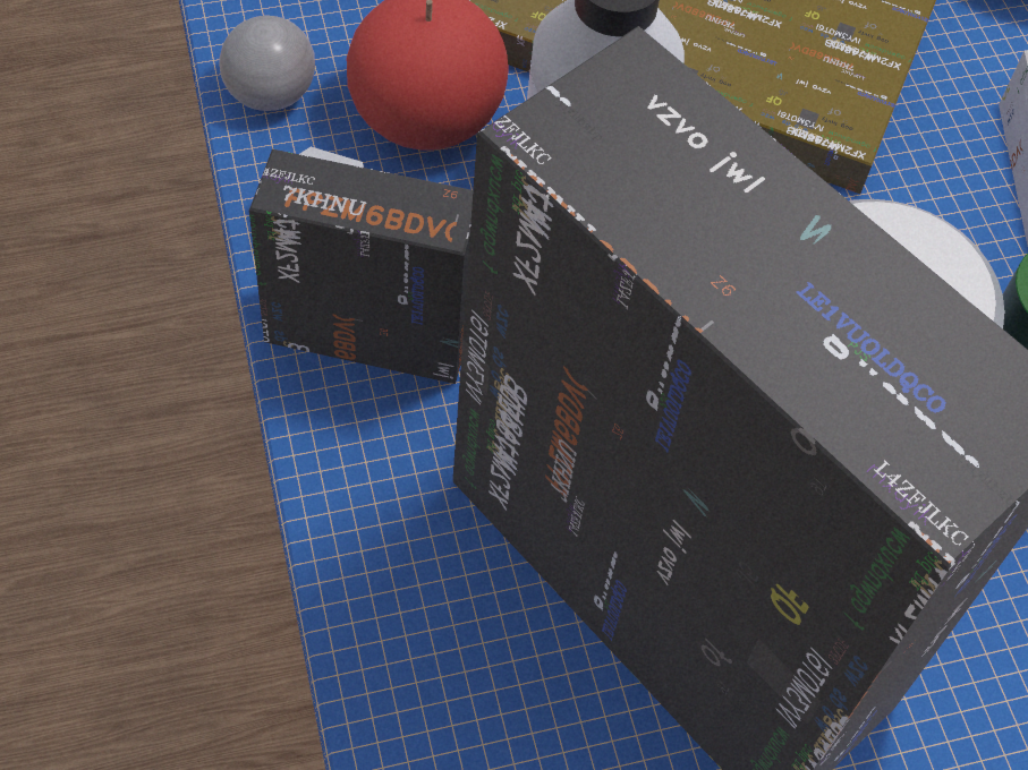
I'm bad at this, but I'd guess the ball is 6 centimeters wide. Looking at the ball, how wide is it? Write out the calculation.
Distance ≈ 68.3 cm
Edge pixels: (220, 63), (314, 63)
Size in the image = 314 - 220 = 94 px
Focal length ≈ 1660 px
Actual size = distance · size in the image / focal length = 68.3 · 94 / 1660 = 3.9 cm
